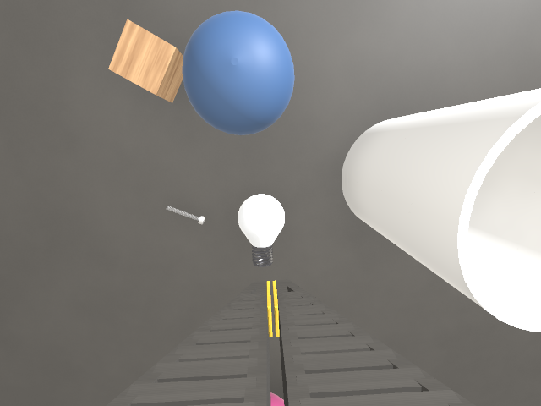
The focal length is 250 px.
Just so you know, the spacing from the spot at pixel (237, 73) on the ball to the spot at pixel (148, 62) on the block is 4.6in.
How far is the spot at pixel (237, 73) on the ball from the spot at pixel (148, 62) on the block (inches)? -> 4.6in
